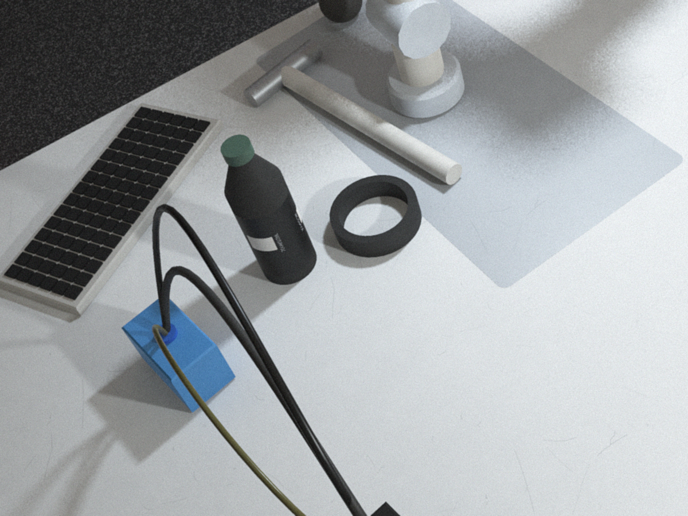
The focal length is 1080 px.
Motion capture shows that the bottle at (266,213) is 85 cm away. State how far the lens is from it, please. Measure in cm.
85 cm

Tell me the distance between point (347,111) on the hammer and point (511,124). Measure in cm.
15.3 cm

